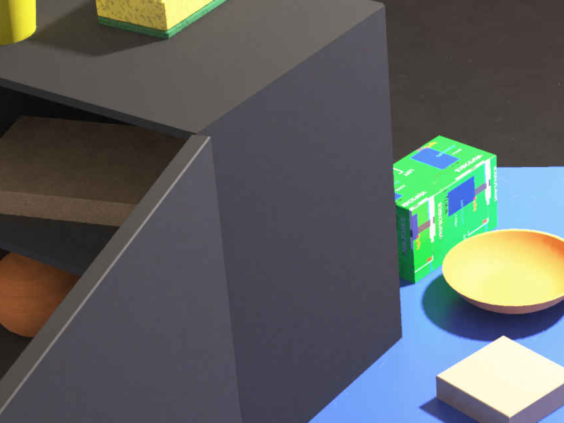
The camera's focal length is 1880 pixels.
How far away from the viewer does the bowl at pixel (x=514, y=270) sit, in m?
1.64 m
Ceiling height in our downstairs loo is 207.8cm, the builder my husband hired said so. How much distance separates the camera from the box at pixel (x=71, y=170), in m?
1.5 m
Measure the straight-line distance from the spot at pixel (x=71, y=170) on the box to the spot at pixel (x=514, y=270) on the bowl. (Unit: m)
0.41 m
